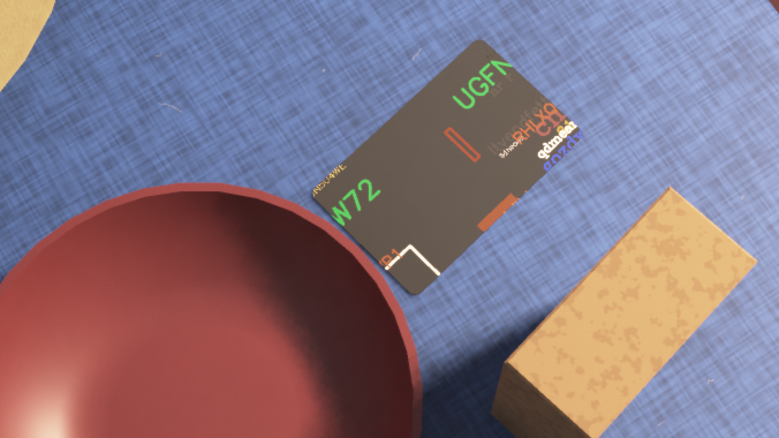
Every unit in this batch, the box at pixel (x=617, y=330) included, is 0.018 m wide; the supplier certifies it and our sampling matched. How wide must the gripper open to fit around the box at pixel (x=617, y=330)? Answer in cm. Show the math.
True span = 1.8 cm (from the question)
So the width is 1.8 cm.
